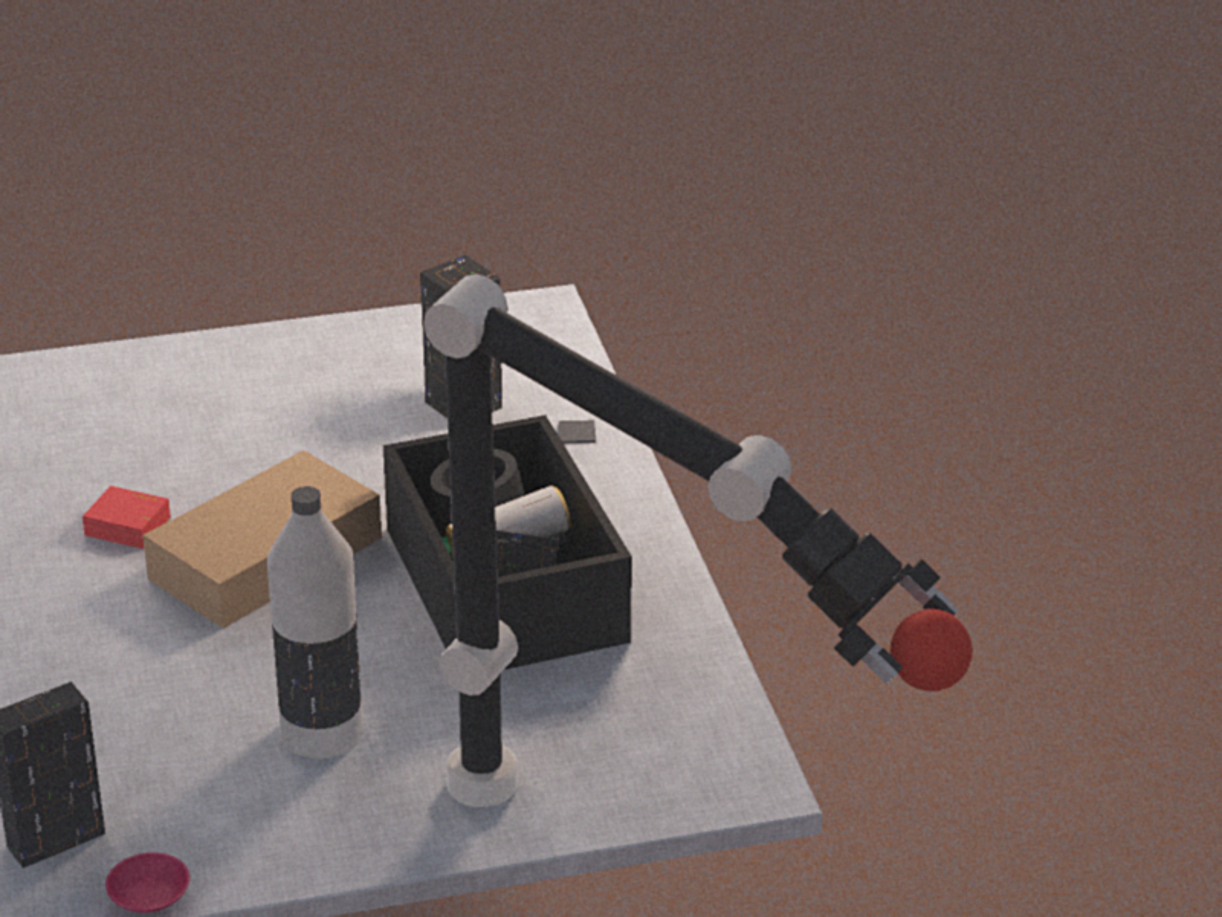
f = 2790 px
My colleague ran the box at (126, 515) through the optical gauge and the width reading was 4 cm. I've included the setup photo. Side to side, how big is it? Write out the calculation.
True size ≈ 4.0 cm (from the question)
No estimate is needed, so the answer is 4.0 cm.
